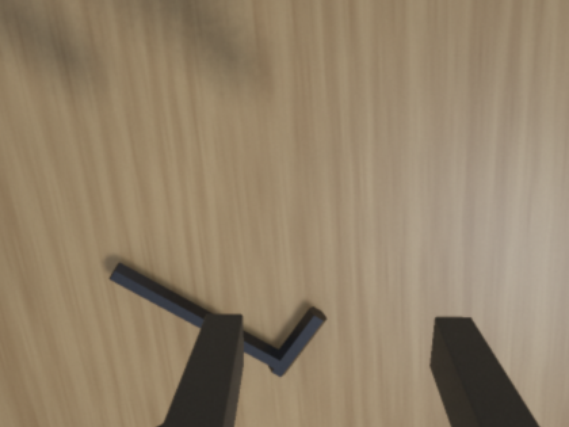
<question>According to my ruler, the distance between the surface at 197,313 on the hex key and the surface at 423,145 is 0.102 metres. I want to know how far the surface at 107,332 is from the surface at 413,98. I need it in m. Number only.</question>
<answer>0.144</answer>
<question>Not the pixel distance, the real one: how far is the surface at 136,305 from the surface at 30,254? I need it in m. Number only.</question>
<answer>0.043</answer>
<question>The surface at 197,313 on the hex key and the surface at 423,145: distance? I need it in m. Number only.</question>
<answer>0.102</answer>
